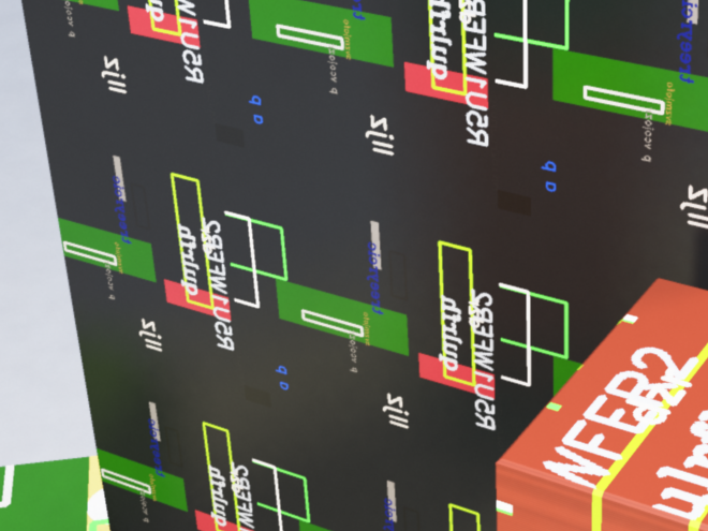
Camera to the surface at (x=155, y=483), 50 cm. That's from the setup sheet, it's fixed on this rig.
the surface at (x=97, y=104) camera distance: 43.9 cm
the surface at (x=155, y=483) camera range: 50 cm
